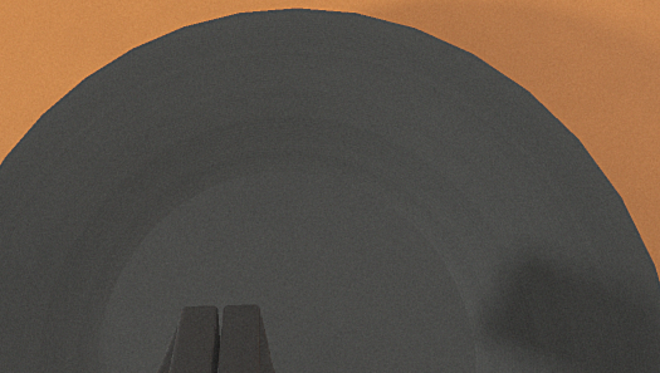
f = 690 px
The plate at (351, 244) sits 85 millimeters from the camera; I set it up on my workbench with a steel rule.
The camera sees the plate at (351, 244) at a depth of 85 millimeters.
